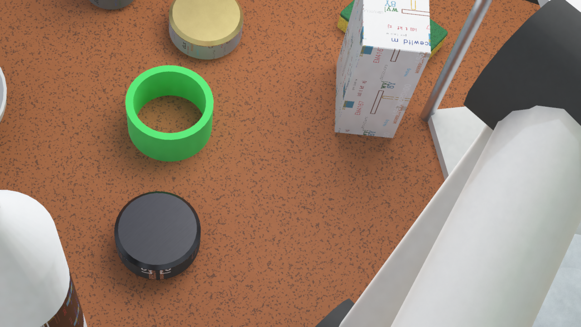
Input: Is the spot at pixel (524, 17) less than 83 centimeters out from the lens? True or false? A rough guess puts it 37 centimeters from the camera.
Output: false
